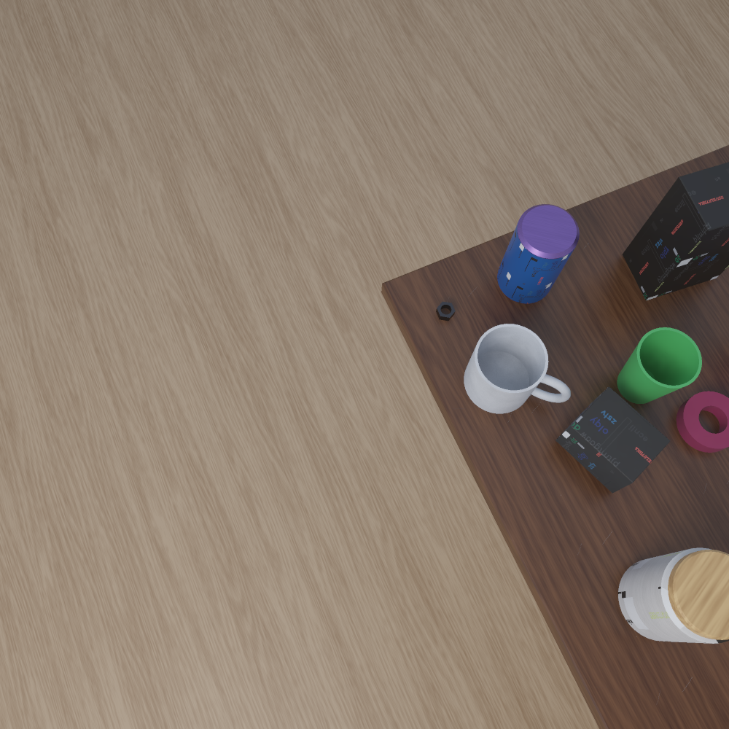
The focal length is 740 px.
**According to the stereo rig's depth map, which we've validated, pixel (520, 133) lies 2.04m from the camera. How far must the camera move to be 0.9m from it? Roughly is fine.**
Going by the figure you gave, it's 1.14m.

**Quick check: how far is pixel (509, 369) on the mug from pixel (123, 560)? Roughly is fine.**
It comes to 1.14m.

